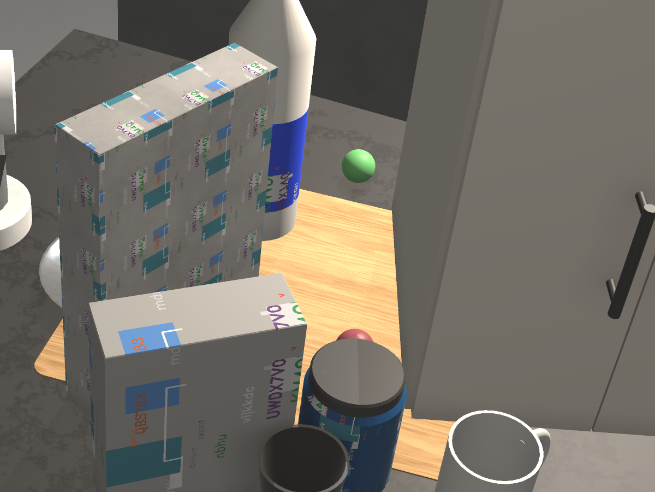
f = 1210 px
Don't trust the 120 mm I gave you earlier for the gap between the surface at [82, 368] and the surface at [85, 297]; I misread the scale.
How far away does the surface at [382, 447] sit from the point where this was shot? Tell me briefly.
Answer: Depth: 1025 mm.
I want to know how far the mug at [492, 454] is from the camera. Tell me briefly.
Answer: Depth: 1058 mm.
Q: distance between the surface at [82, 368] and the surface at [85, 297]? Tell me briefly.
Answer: Close to 91 mm.
